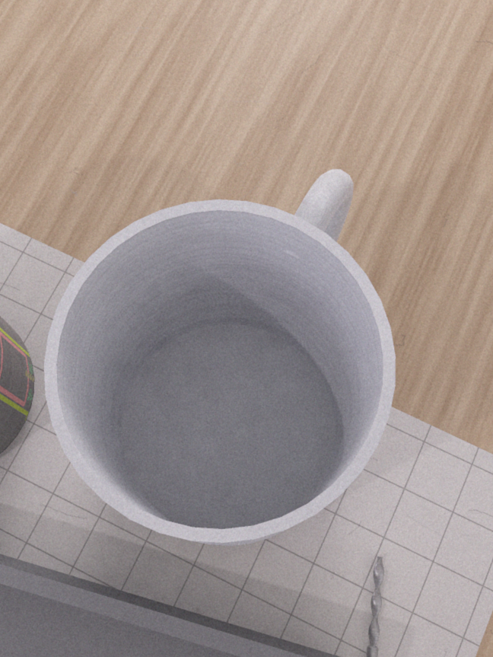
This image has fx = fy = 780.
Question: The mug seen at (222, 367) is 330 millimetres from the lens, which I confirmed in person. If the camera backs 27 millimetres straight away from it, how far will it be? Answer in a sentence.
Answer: It works out to 357 millimetres.

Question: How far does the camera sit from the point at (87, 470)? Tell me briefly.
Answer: 203 millimetres from the camera.

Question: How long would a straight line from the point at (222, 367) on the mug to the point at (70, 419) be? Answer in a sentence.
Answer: It comes to 120 millimetres.

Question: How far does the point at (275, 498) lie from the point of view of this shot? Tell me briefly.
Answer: 315 millimetres from the camera.

